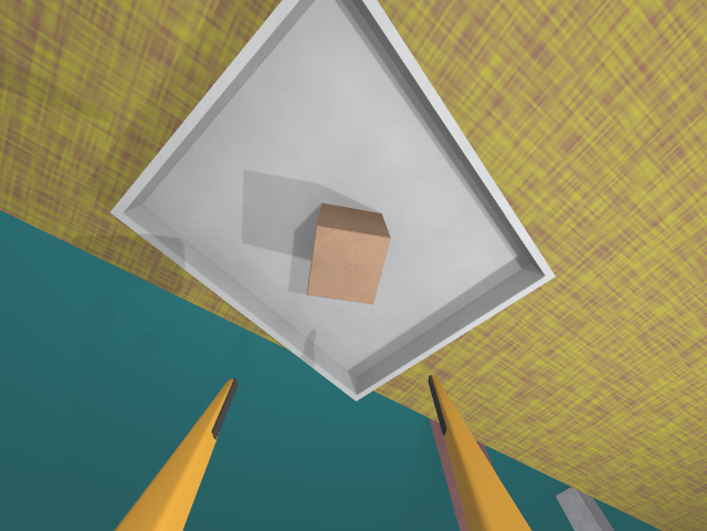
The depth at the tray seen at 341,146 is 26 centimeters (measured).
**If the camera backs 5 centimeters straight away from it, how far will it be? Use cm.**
31

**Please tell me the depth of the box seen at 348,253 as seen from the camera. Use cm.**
24

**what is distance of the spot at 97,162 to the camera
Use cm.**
26

